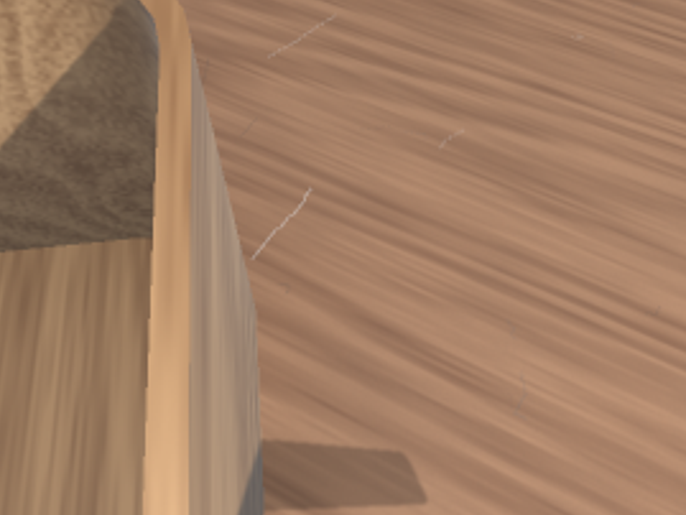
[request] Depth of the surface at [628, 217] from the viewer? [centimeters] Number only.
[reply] 24.8
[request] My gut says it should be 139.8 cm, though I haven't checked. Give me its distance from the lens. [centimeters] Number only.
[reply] 24.8
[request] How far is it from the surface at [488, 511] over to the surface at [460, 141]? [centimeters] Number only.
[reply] 11.4
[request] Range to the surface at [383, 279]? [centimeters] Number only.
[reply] 24
